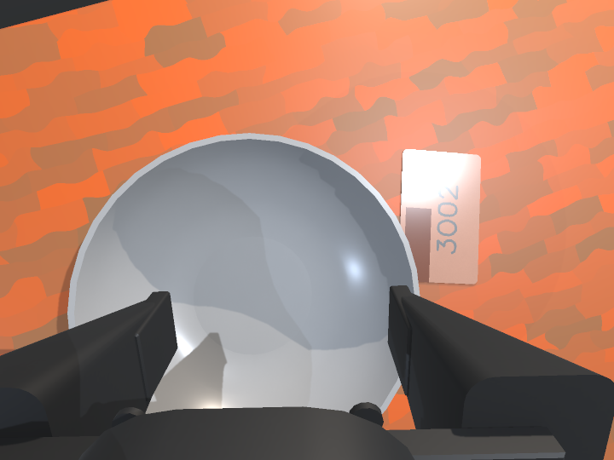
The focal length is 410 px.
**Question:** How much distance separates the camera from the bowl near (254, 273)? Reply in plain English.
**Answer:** The camera is separated from the bowl near (254, 273) by 24.7 cm.

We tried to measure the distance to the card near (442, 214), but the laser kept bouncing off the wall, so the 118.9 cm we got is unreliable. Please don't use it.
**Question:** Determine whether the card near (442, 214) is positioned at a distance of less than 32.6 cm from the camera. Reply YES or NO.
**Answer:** YES.

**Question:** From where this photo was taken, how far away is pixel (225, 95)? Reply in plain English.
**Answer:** Along the camera's viewing axis, pixel (225, 95) is 25.4 cm out.

